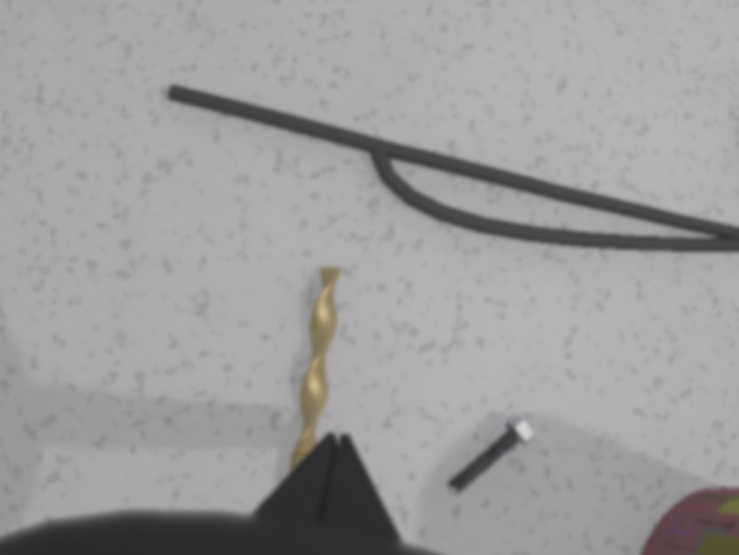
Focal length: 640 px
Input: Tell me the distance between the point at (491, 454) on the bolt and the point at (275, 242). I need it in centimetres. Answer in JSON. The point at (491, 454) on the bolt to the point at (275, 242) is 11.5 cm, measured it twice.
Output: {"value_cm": 11.5}
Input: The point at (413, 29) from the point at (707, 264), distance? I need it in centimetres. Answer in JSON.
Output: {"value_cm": 17.6}
